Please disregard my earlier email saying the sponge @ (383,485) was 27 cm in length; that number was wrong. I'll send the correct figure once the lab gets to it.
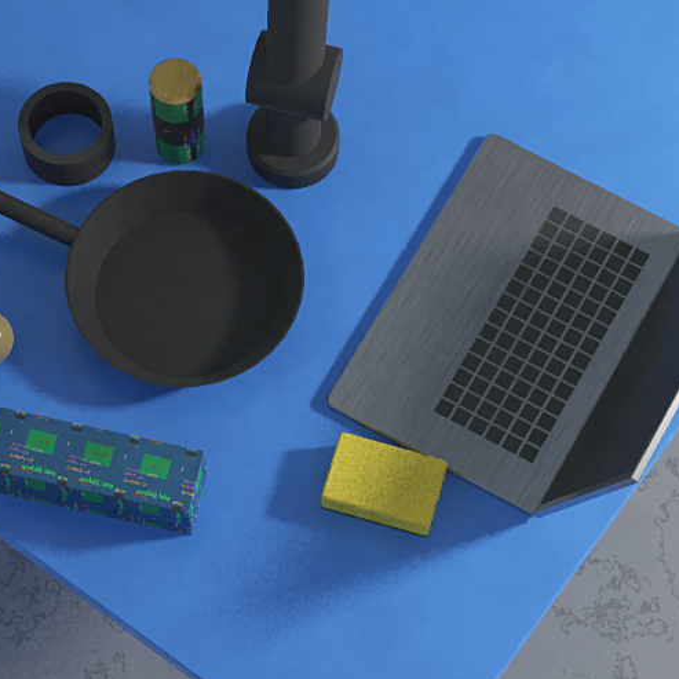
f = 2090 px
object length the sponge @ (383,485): 11 cm
